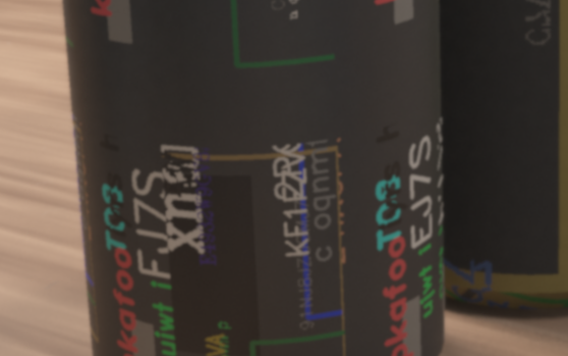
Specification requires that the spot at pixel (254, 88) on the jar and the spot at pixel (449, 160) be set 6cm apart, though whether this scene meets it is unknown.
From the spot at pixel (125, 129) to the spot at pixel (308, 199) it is 3.3cm.
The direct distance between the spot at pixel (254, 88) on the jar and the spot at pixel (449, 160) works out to 7.5cm.
